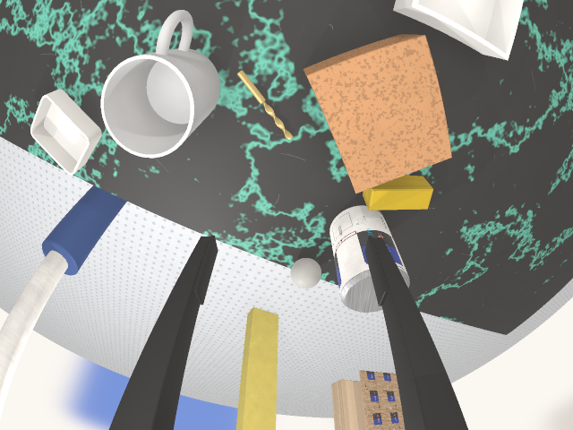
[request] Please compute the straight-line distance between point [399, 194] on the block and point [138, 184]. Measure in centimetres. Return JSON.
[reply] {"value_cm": 31.2}
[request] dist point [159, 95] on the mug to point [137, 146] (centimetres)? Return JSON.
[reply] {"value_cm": 7.6}
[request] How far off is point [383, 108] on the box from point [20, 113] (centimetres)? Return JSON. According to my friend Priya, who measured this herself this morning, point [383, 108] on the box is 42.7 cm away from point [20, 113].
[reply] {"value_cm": 42.7}
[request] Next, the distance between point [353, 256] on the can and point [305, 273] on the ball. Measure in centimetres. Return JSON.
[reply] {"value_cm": 9.1}
